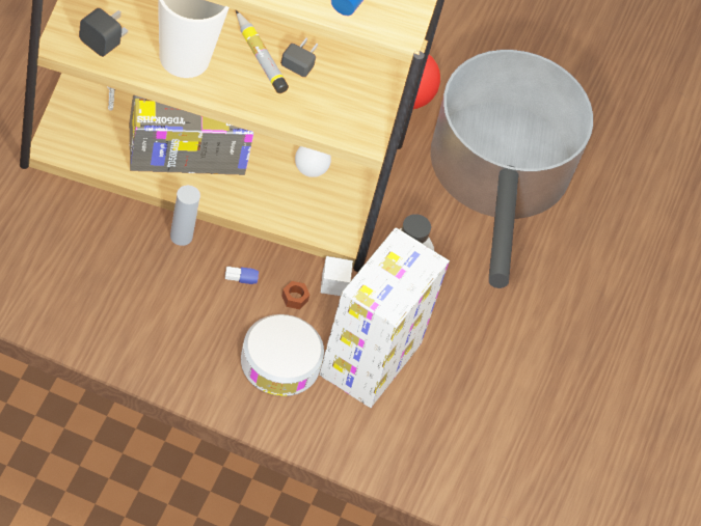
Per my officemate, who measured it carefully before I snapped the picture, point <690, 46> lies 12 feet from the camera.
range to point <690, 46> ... 12 feet
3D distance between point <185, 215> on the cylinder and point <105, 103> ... 0.8 feet
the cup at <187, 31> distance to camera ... 10.1 feet
